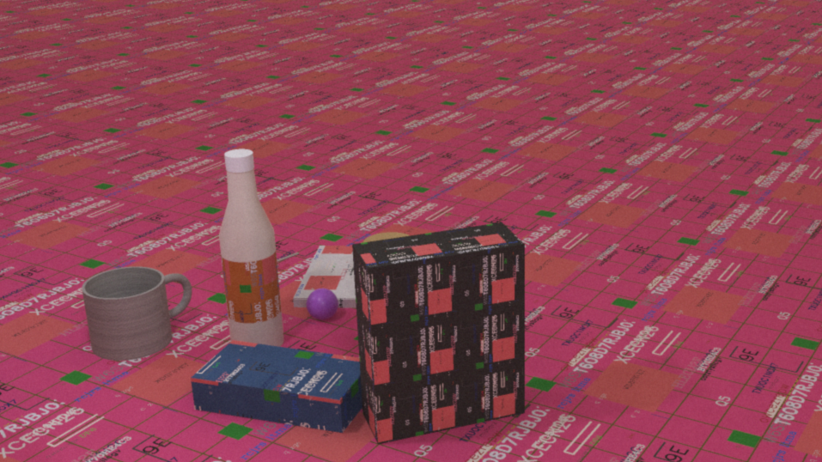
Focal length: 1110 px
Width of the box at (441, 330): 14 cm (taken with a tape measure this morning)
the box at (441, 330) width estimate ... 14 cm
